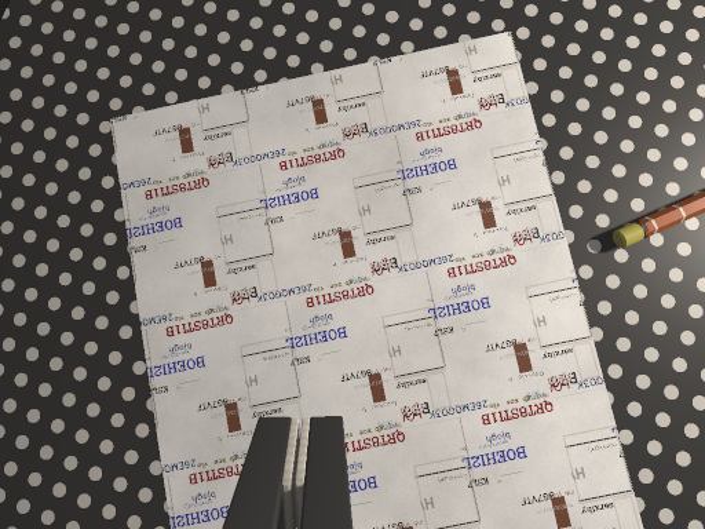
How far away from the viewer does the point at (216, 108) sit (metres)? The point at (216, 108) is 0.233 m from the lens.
0.233 m
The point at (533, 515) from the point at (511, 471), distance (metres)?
about 0.021 m
